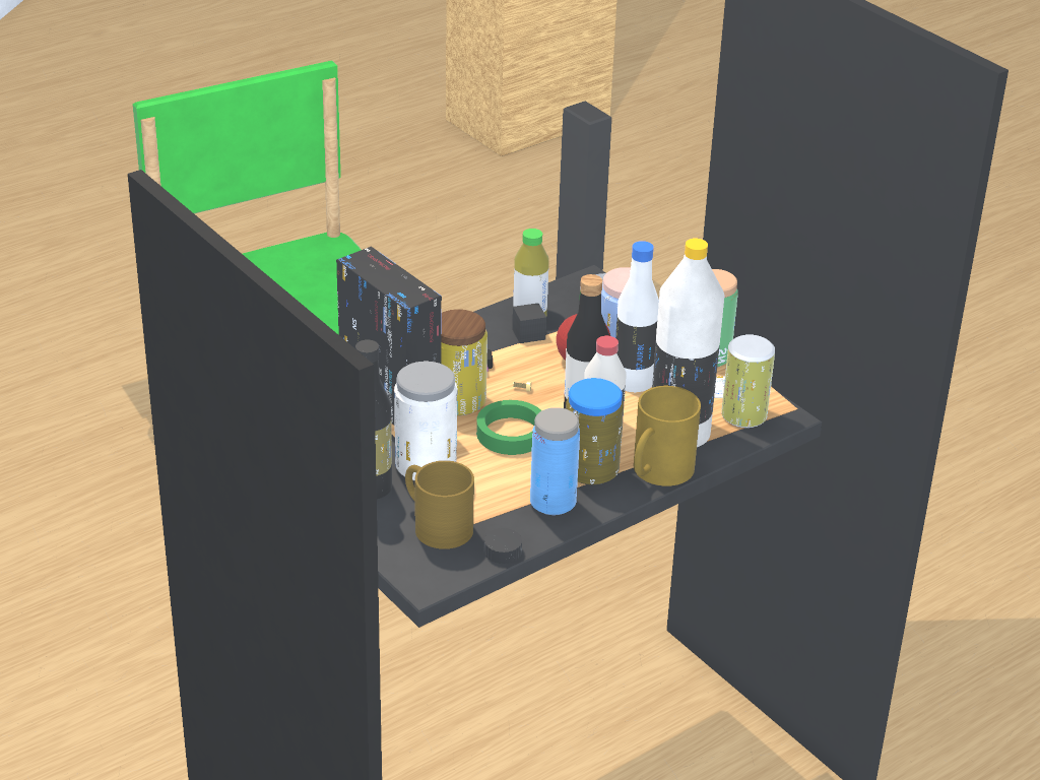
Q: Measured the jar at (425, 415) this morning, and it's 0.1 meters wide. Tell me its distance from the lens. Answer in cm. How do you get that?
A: Real span = 10.0 cm (given)
Edges: (395, 418), (456, 418)
Span in the image = 456 − 395 = 61 px
Focal length ≈ 1980 px
Distance from the camera = focal length × real span ÷ span in the image = 1980 × 10.0 ÷ 61 = 324.6 cm
